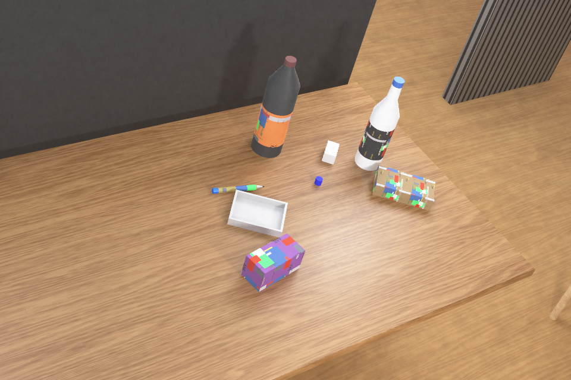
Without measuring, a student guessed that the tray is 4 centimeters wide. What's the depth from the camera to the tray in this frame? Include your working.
Physical size ≈ 14.1 cm
Edge pixels: (231, 206), (284, 220)
Size in pixels = sqrt((284 - 231)^2 + (220 - 206)^2) = 55 px
Focal length ≈ 870 px
Distance from the camera = focal length * physical size / size in pixels = 870 * 14.1 / 55 = 223.0 cm
